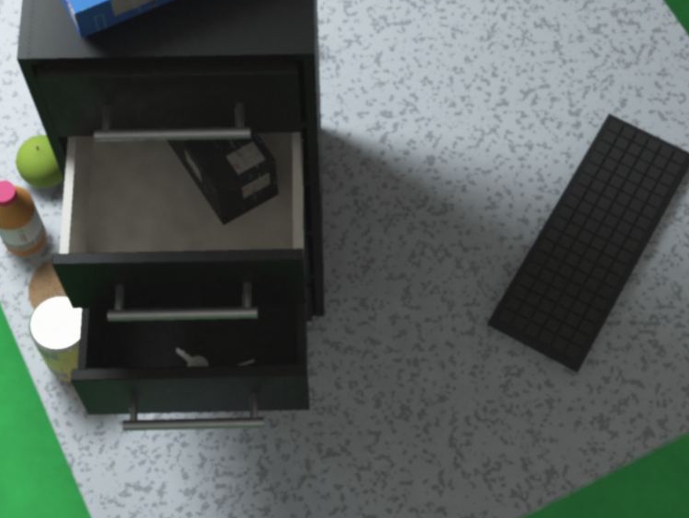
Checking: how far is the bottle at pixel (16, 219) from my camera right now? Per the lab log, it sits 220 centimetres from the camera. 220 centimetres
